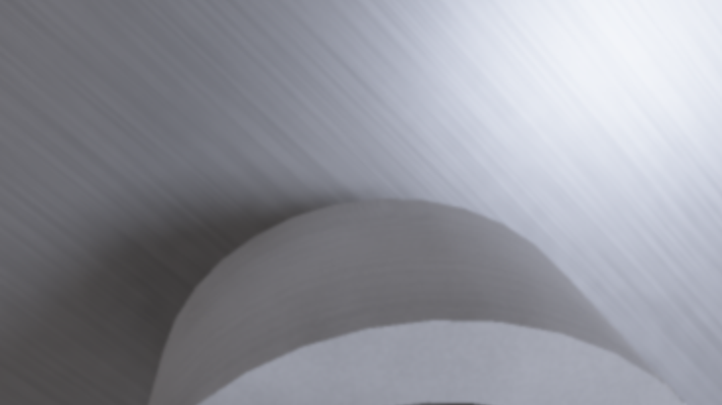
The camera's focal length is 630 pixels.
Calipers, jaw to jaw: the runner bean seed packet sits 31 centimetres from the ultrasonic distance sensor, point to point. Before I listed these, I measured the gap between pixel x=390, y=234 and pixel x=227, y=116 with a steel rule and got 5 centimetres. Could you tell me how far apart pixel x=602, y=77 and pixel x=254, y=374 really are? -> 11 centimetres
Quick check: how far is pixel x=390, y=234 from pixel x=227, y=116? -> 5 centimetres
